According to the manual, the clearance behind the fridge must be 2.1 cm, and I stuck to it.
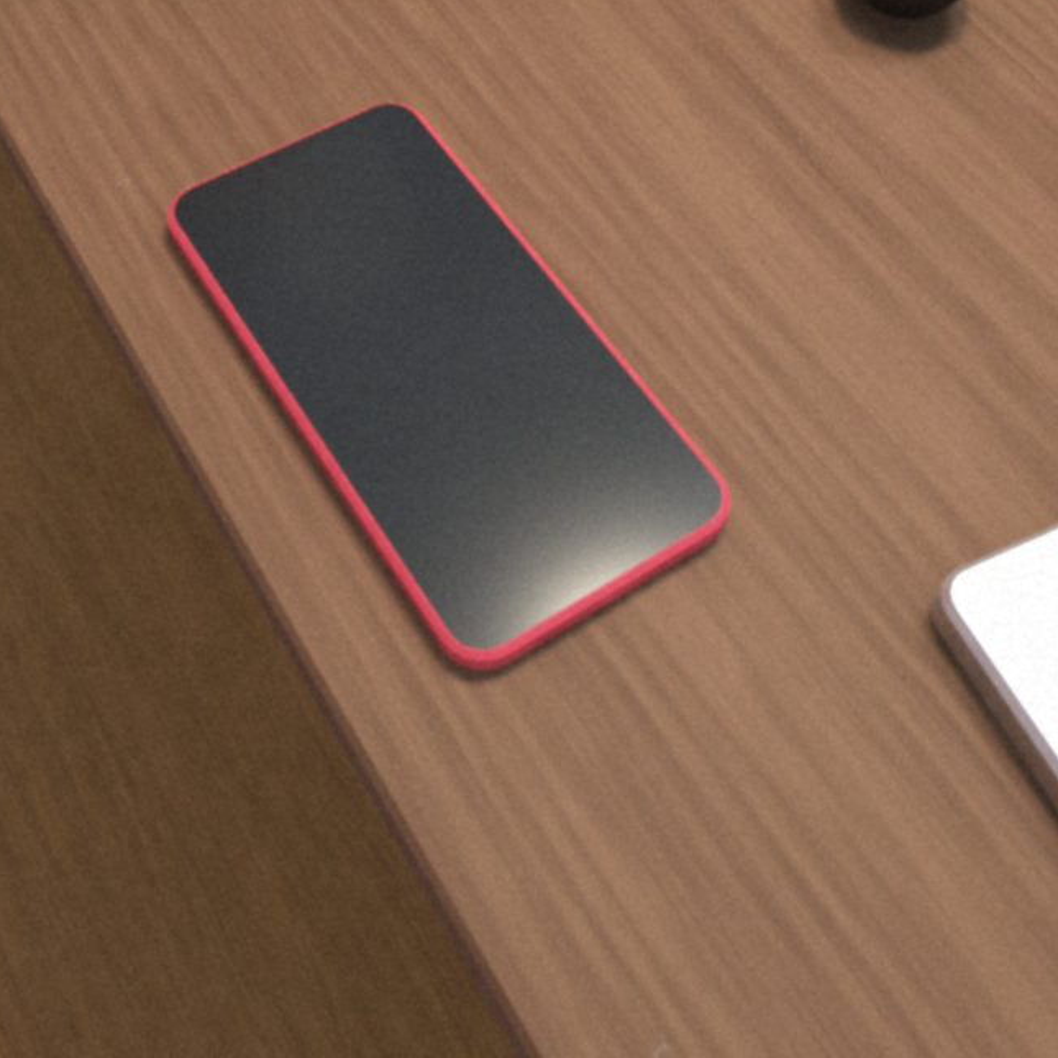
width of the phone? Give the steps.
Depth ≈ 34.0 cm
Opposite edges: (314, 453), (564, 288)
Apparent size = sqrt((564 - 314)^2 + (453 - 288)^2) = 300 px
Focal length ≈ 1380 px
Real size = depth * apparent size / focal length = 34.0 * 300 / 1380 = 7.4 cm
